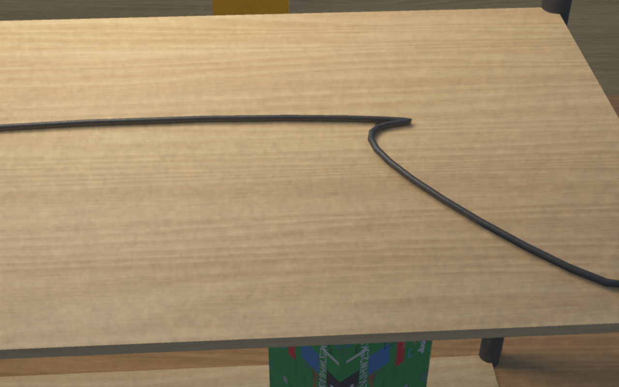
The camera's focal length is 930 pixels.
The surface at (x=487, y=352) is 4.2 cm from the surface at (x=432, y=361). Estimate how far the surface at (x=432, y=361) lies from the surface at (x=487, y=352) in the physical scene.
4.2 cm.
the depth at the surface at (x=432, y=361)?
About 71.5 cm.
